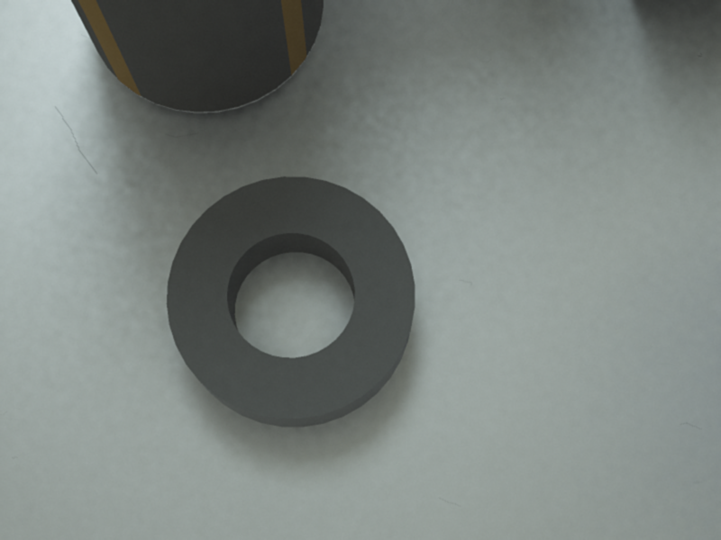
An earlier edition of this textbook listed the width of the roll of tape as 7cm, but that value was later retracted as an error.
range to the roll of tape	29.2cm
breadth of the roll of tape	6.3cm
